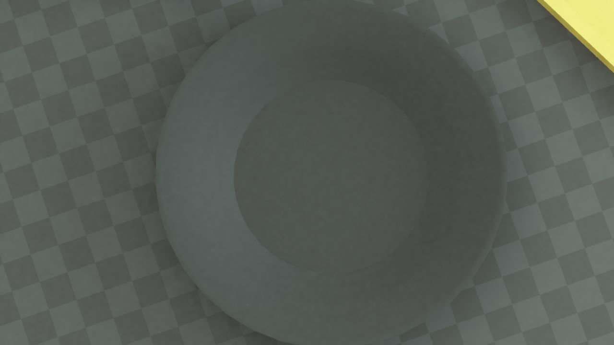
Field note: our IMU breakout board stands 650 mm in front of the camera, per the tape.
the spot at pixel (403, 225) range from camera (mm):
938
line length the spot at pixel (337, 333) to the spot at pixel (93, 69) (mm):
181
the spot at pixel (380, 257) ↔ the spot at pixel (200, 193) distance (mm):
94
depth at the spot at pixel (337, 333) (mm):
916
